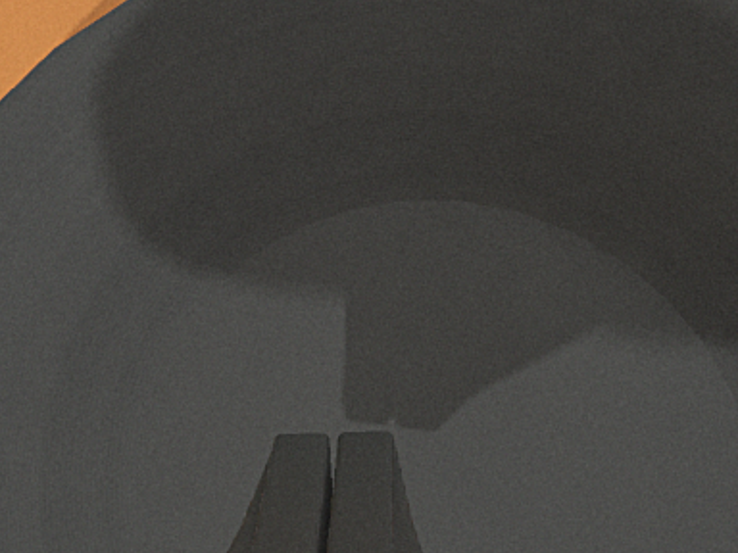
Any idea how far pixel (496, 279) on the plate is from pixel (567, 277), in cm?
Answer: 1 cm
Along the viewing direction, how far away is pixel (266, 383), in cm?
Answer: 16.5 cm
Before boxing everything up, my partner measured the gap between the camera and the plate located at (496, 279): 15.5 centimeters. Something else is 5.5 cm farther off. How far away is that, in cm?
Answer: 21 cm
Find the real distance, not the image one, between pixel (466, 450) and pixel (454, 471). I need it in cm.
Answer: 0.4 cm
